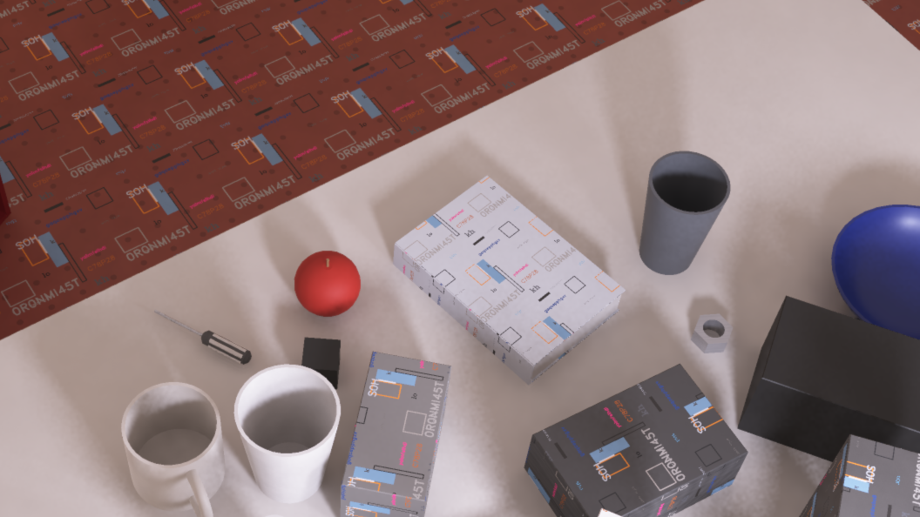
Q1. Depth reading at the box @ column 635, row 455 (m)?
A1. 1.25 m.

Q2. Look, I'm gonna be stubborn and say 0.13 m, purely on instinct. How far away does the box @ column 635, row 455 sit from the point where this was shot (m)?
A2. 1.25 m.

